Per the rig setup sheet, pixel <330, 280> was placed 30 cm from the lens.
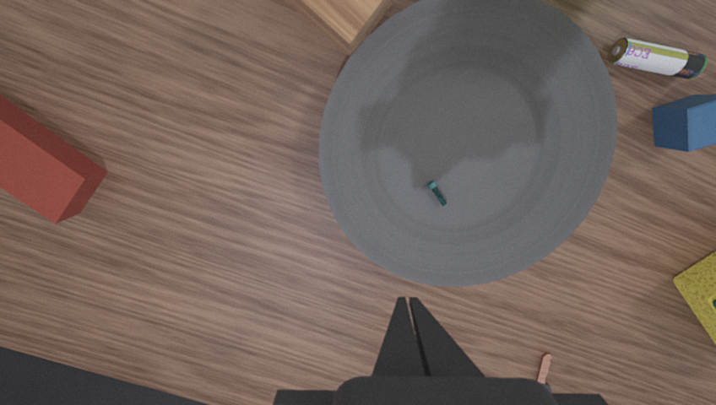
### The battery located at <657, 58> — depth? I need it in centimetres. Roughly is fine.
23 cm

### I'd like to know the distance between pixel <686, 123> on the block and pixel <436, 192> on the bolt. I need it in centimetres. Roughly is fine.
18 cm

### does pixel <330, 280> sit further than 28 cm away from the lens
yes

